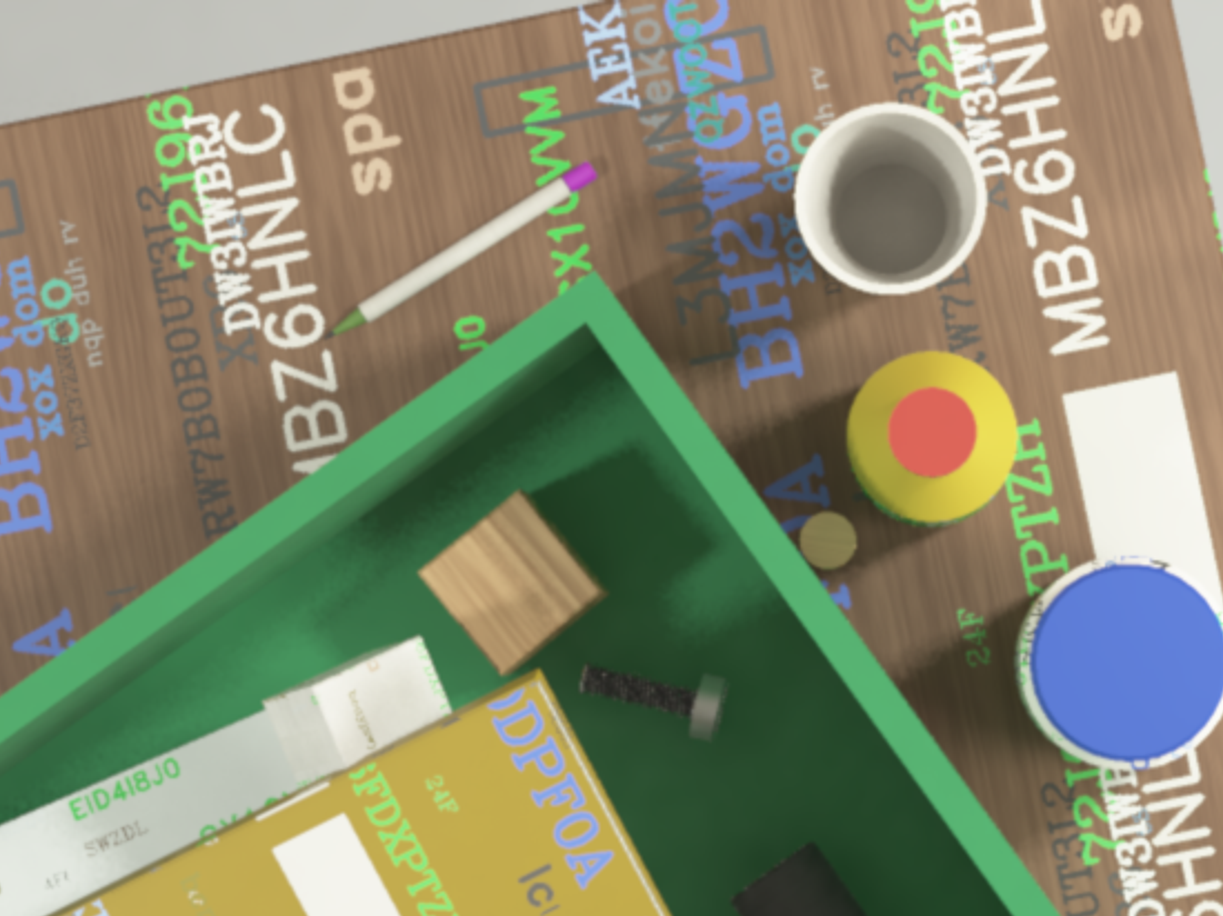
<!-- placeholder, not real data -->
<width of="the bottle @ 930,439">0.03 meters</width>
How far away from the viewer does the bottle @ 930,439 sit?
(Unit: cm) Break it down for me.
Physical span ≈ 5.7 cm
Edges: (848, 439), (1015, 439)
Apparent span = 1015 - 848 = 167 px
Focal length ≈ 5570 px
Depth = focal length × physical span / apparent span = 5570 × 5.7 / 167 = 190.1 cm
